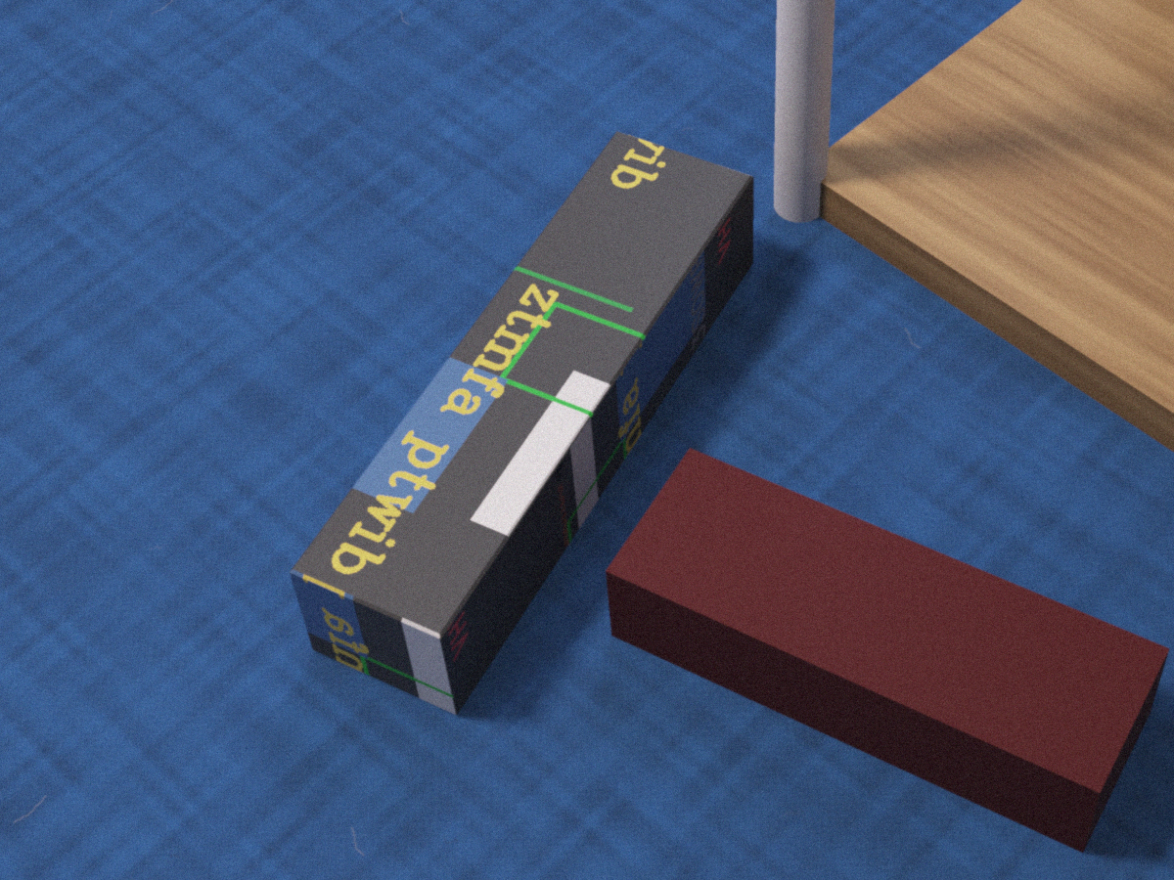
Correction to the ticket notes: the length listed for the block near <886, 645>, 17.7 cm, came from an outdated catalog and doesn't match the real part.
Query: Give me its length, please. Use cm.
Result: 13.4 cm, roughly.
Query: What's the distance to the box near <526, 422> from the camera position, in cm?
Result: Close to 55 cm.
